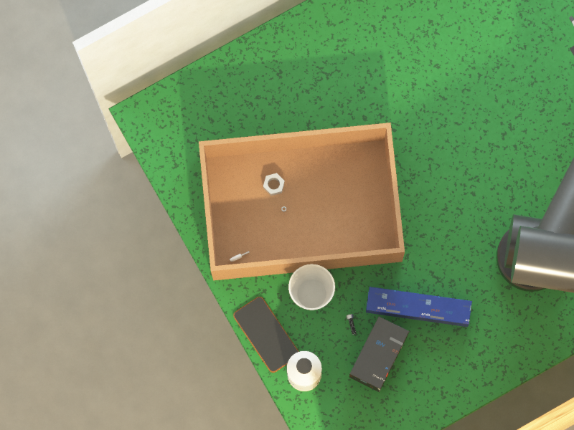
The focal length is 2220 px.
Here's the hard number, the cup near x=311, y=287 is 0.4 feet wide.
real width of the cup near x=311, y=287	0.4 feet.
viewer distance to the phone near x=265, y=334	19.5 feet.
